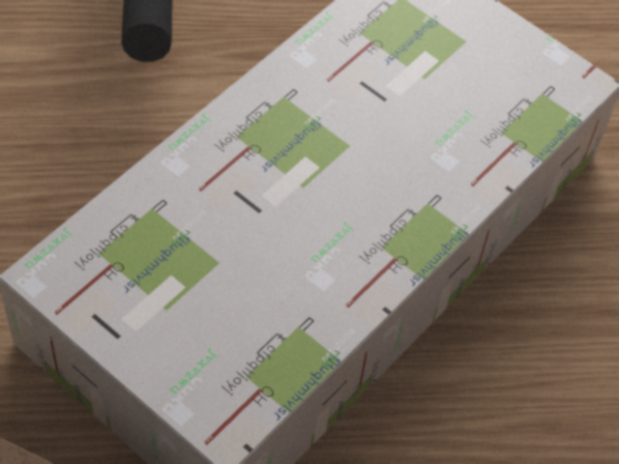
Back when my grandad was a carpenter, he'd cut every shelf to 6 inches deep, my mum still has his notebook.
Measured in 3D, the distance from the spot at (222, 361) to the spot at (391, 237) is 3.5 inches.
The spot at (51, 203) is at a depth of 25.7 inches.
